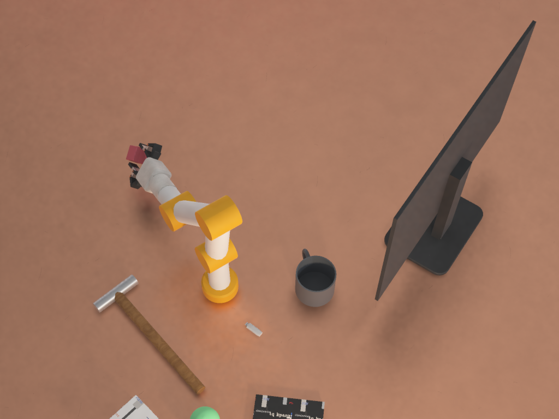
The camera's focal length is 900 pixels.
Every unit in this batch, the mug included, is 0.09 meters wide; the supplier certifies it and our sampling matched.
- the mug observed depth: 2.04 meters
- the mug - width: 0.09 meters
